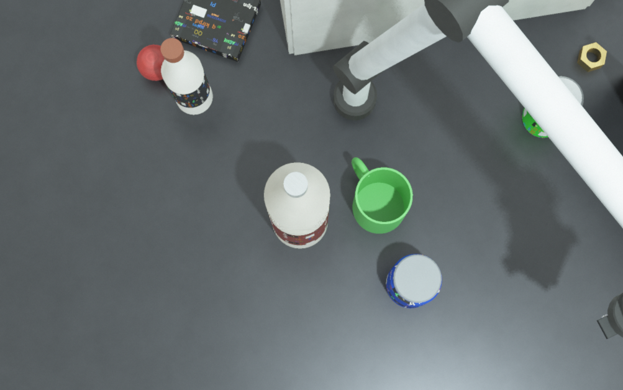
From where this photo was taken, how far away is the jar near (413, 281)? The camera depth at the jar near (413, 281) is 1.3 meters.
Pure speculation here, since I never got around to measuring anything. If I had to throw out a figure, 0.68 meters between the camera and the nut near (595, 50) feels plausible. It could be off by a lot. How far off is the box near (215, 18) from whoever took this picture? The depth of the box near (215, 18) is 1.47 meters.
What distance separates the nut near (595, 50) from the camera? The camera depth at the nut near (595, 50) is 1.46 meters.
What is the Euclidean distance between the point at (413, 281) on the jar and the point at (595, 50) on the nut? Going straight from the point at (413, 281) on the jar to the point at (595, 50) on the nut covers 0.5 meters.
